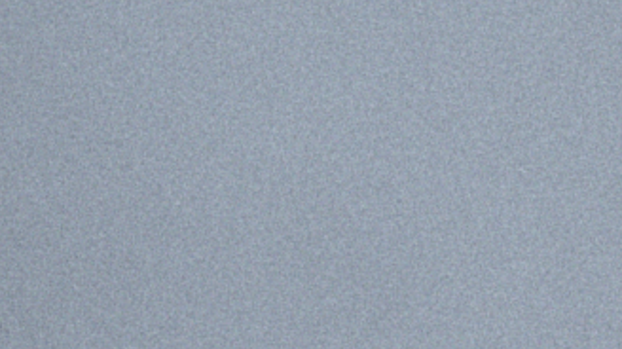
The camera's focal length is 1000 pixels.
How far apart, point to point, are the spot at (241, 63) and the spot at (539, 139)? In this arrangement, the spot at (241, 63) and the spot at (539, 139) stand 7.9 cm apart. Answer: 7.9 cm
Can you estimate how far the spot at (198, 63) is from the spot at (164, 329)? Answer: 6.8 cm
